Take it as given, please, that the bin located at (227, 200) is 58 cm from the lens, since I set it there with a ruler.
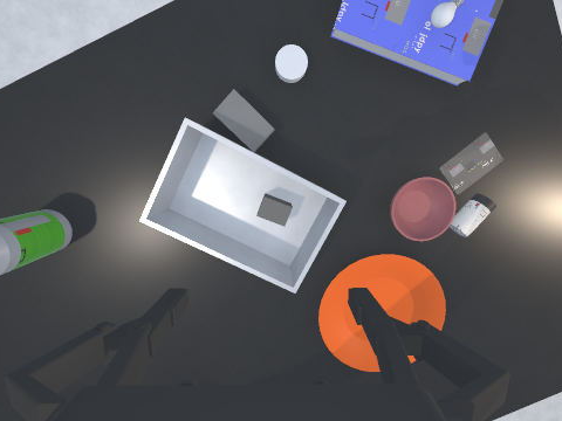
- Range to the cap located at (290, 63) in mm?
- 517 millimeters
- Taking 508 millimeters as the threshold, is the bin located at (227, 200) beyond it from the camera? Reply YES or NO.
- YES
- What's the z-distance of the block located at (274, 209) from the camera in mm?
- 532 millimeters
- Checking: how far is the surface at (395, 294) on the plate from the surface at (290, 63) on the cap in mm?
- 525 millimeters
